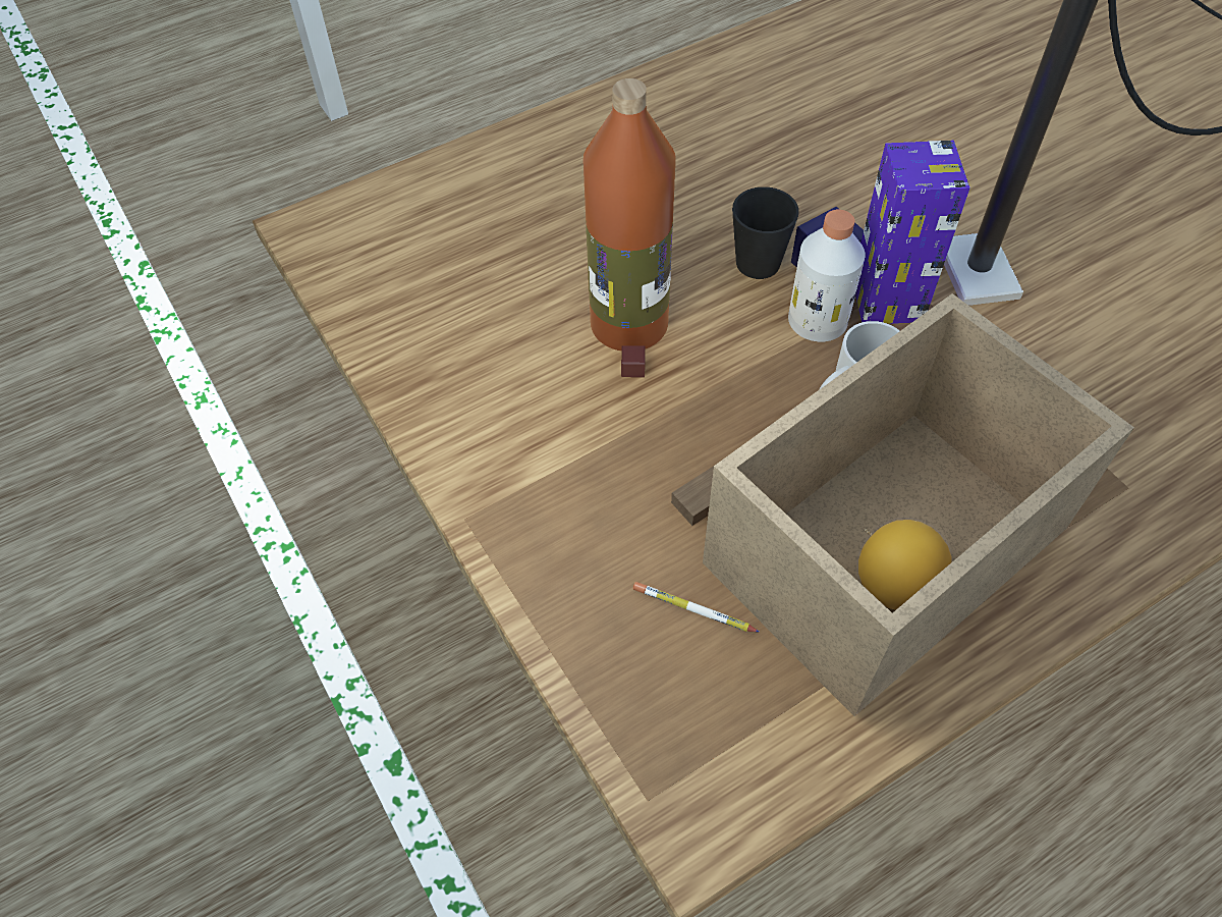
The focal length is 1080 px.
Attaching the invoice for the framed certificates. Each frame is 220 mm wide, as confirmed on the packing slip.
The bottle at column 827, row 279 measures 64 mm across.
